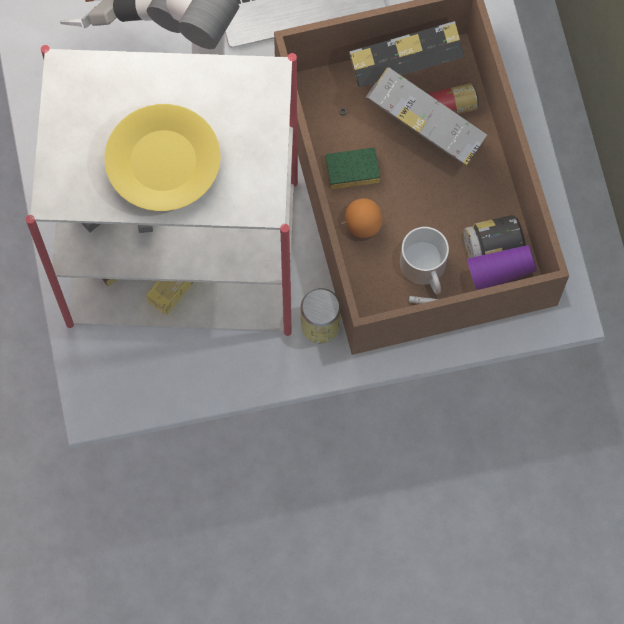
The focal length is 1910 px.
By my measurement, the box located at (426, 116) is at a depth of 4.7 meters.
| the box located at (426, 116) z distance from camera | 4.7 meters. |
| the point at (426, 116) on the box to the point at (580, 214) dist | 1.26 meters. |
